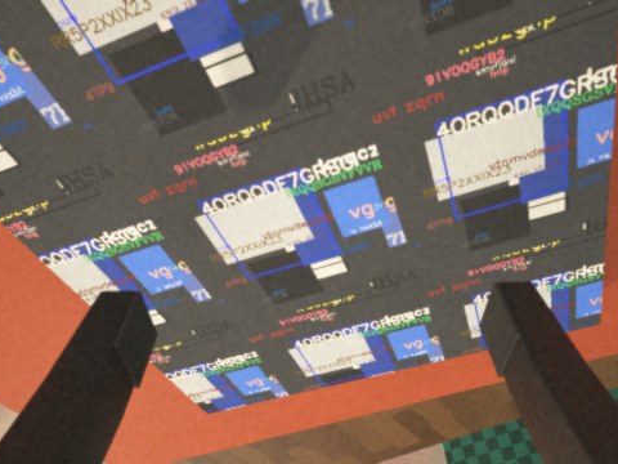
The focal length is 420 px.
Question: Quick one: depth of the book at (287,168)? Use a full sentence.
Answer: The book at (287,168) has a depth from the camera of 10.9 centimeters.

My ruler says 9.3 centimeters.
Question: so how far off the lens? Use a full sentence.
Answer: The scene depth at the book at (287,168) is 9.3 centimeters.

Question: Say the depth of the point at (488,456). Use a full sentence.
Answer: The distance from the camera to the point at (488,456) is 41.3 centimeters.

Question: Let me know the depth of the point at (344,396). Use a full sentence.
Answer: Relative to the camera, the point at (344,396) sits at a depth of 16.6 centimeters.

